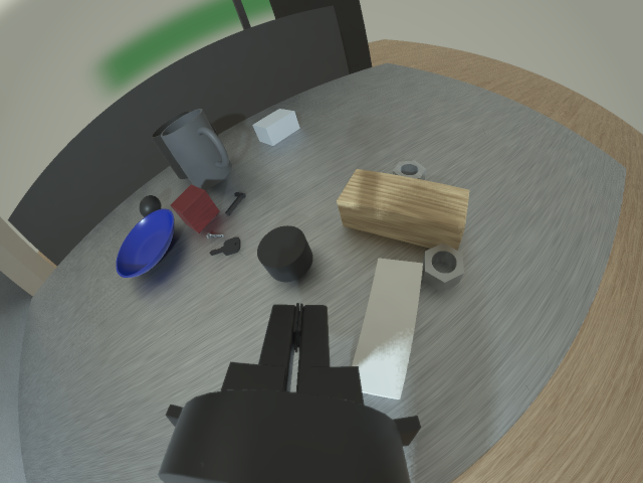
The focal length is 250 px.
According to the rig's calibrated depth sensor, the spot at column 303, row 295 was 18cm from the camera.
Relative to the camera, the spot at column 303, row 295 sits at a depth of 18cm.
